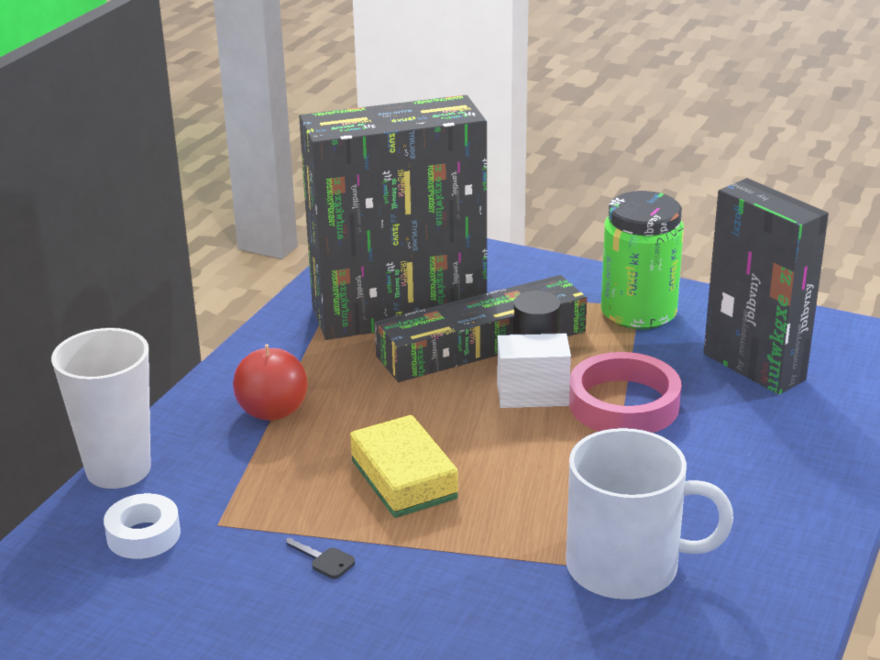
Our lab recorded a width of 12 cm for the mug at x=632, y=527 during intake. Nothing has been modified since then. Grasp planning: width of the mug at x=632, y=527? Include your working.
Real size ≈ 12.0 cm (your figure)
No estimate is needed, so the answer is 12.0 cm.
